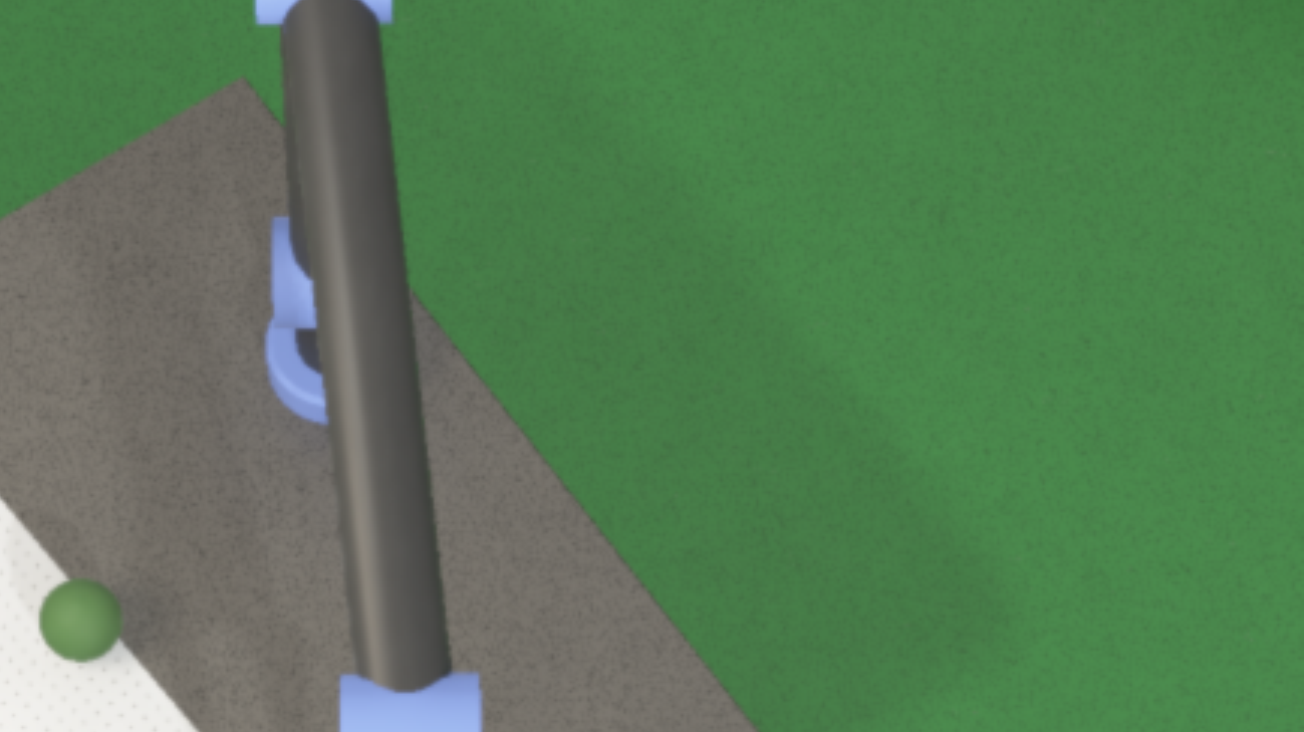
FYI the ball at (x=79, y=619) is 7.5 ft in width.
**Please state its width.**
It looks closer to 0.2 ft, so I'd double-check that 7.5 ft.

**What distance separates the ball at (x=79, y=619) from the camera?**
10 ft

